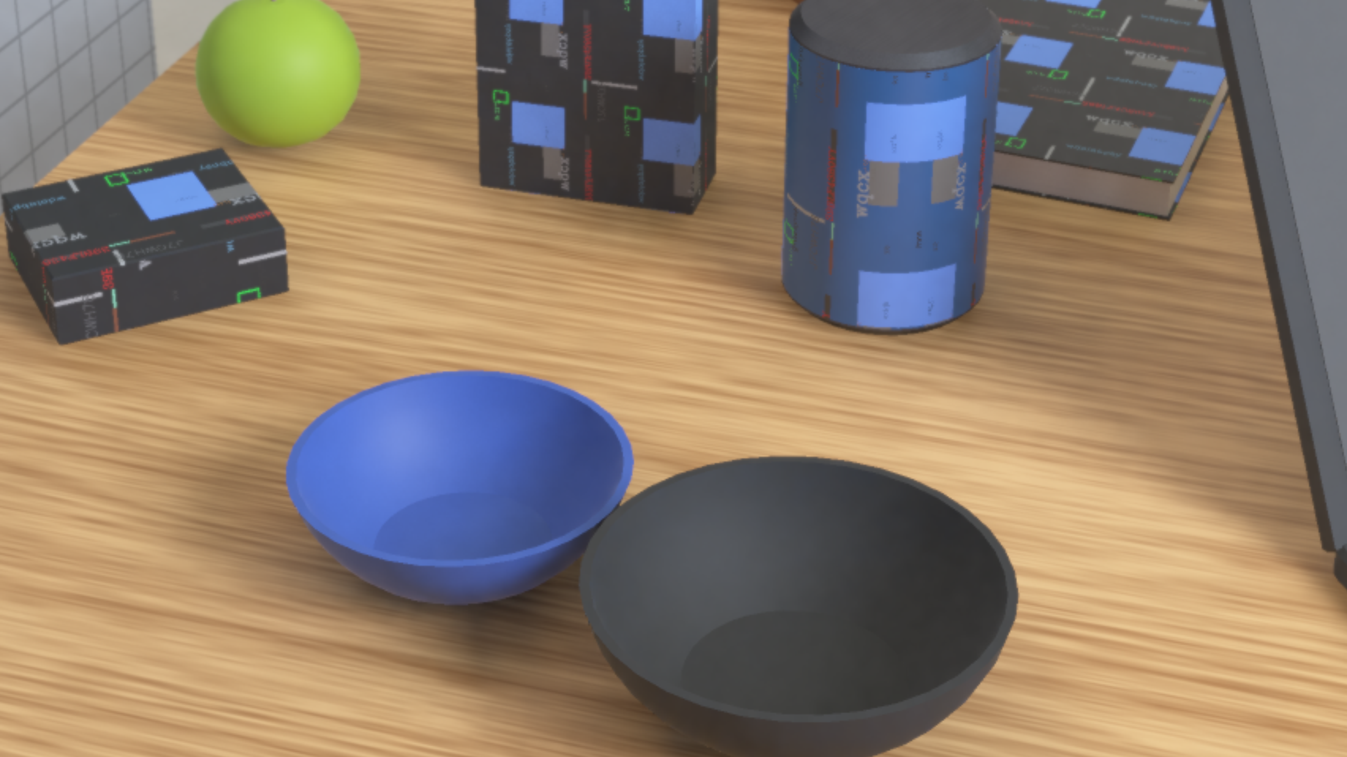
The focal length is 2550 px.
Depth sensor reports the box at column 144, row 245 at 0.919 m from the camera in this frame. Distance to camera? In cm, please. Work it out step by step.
Distance from the camera = 91.9 cm (your figure)
Answer: 91.9 cm
